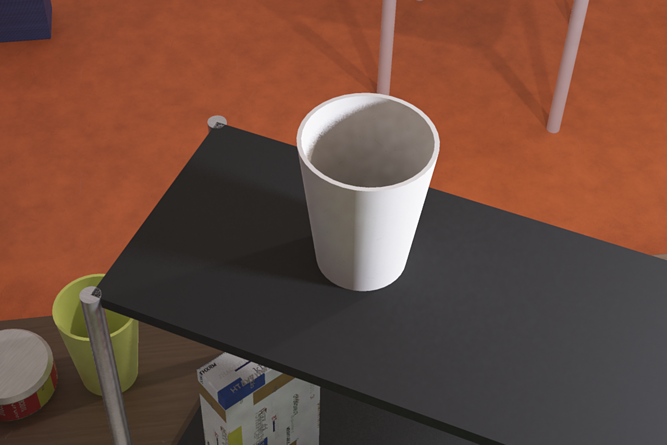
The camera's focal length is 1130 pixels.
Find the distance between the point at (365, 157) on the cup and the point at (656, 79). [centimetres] approx. 197.3 cm
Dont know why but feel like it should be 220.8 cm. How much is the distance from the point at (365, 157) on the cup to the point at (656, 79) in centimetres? approx. 197.3 cm
